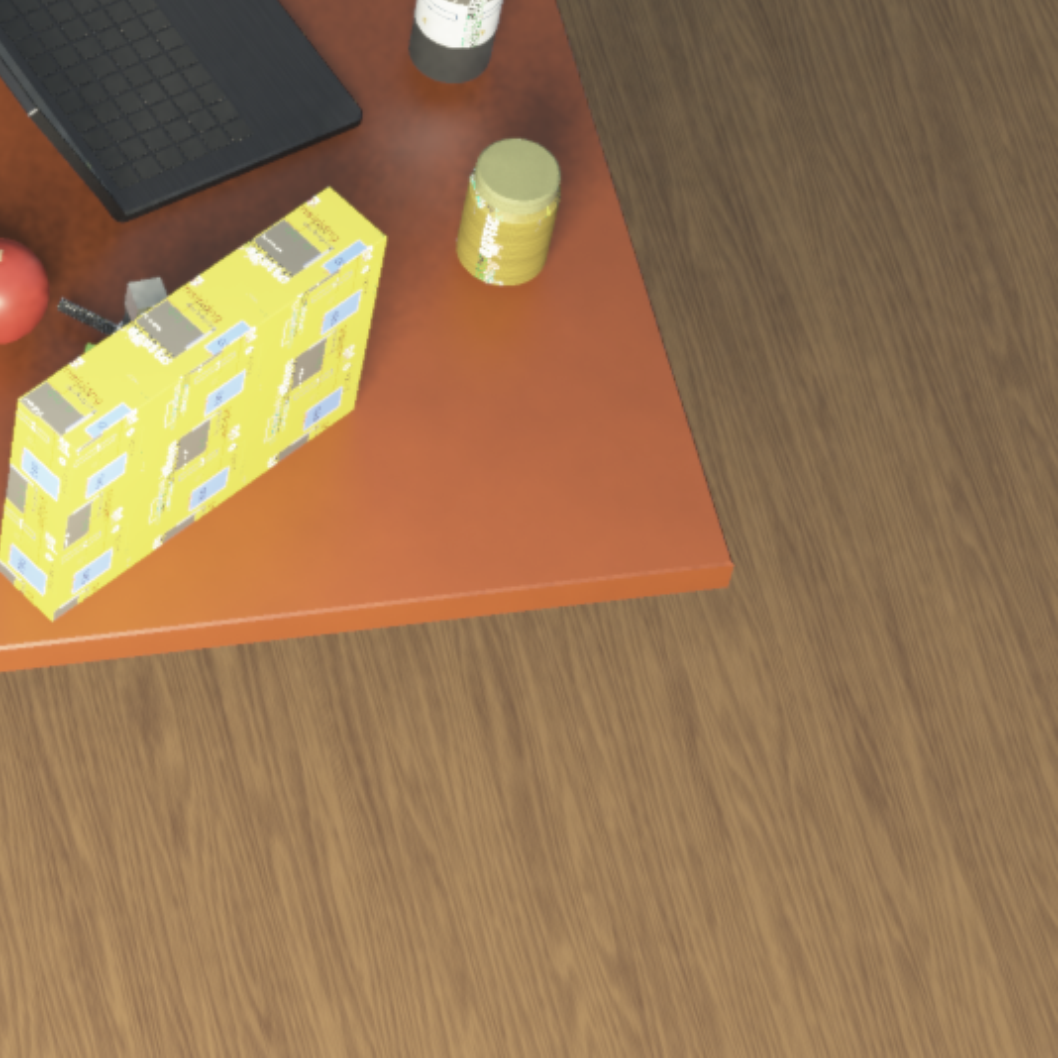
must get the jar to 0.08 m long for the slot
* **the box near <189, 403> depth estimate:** 4.46 m
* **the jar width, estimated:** 0.06 m
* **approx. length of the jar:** 0.11 m
